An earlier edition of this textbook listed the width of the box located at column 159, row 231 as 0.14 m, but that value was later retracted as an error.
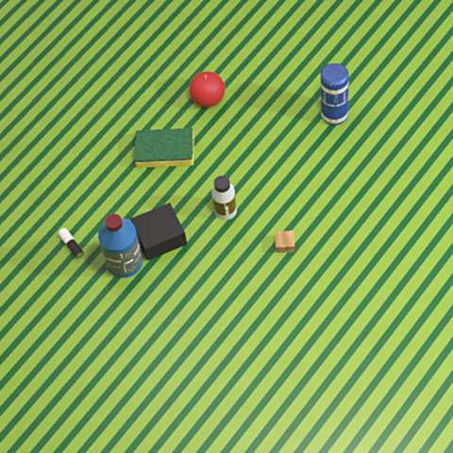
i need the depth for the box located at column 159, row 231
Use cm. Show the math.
True size: about 8.3 cm
Endpoints: (138, 239), (179, 222)
Size in the image = sqrt((179 - 138)^2 + (239 - 222)^2) = 44 px
Focal length: about 1320 px
Distance from the camera = focal length * true size / size in the image = 1320 * 8.3 / 44 = 249.0 cm
